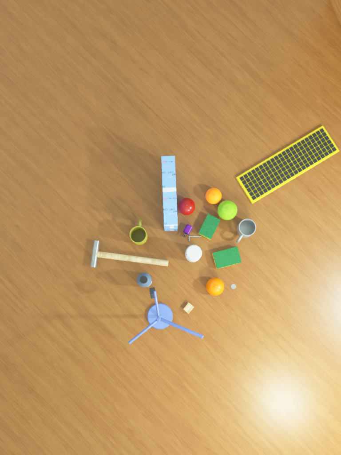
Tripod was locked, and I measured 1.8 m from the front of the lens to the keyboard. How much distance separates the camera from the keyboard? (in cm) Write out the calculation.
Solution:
Depth ≈ 180.0 cm (given)
So the depth is 180.0 cm.
